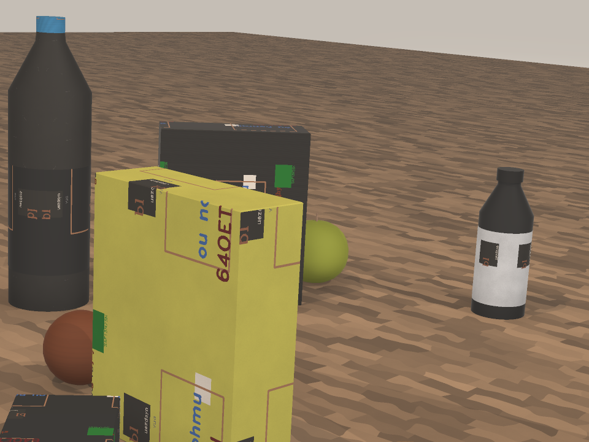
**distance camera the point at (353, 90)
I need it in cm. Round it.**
381 centimeters

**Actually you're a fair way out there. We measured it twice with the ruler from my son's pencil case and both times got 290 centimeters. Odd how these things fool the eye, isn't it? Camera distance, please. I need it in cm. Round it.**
290 centimeters

